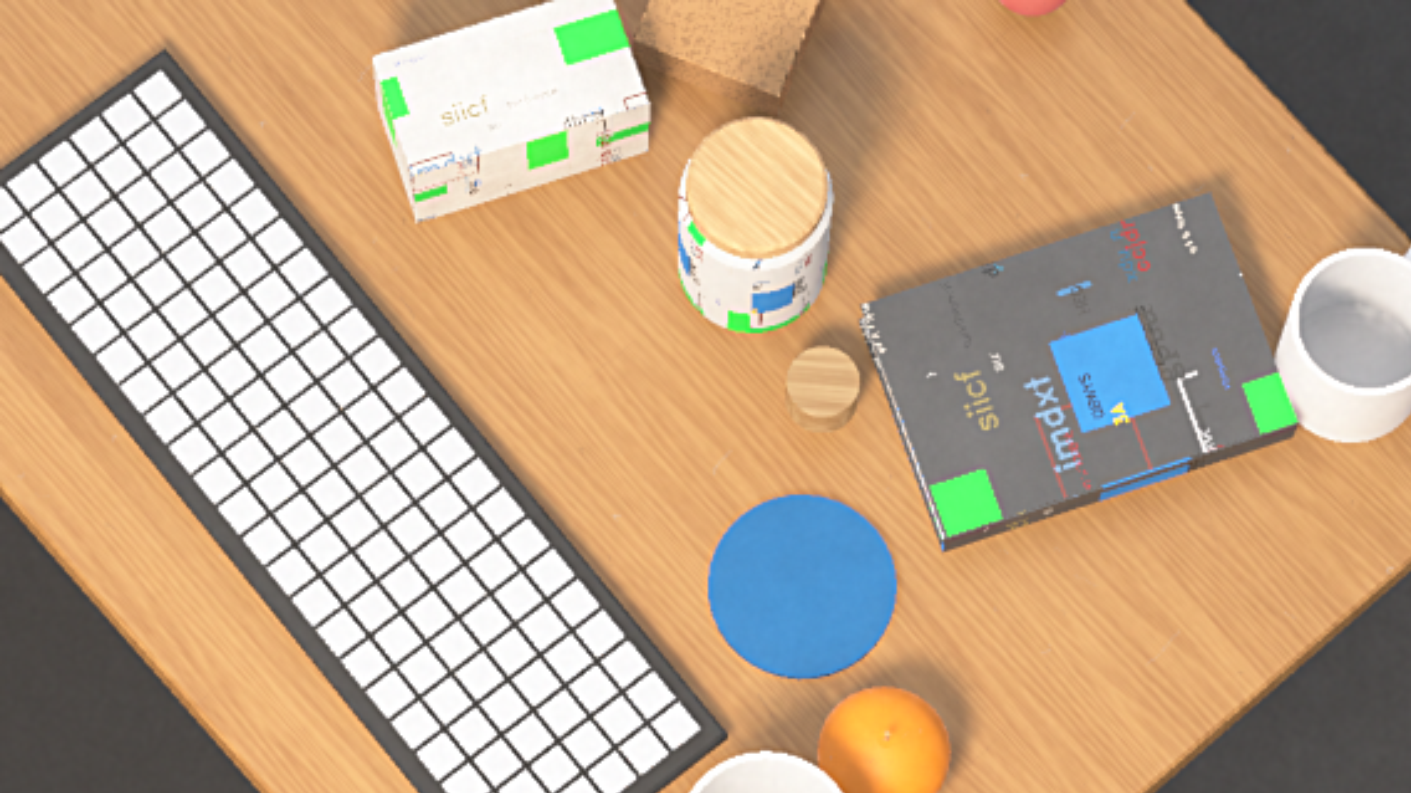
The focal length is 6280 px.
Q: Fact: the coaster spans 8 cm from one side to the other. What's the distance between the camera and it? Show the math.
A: Real size ≈ 8.0 cm (your figure)
Endpoints: (709, 586), (895, 586)
Size in the image = 895 - 709 = 186 px
Depth = focal length · real size / size in the image = 6280 · 8.0 / 186 = 270.1 cm
